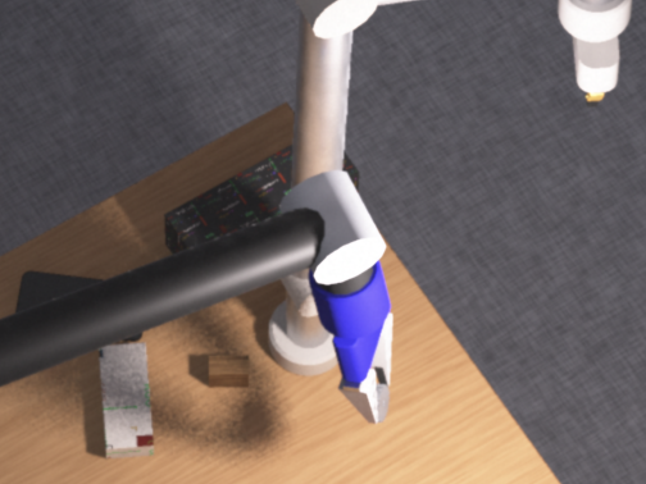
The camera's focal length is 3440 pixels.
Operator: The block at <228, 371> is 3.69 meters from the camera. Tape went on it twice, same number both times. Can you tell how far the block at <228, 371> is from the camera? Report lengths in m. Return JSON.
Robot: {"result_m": 3.69}
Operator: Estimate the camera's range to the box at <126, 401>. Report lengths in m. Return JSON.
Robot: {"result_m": 3.68}
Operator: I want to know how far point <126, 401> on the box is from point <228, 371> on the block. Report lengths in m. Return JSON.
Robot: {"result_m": 0.11}
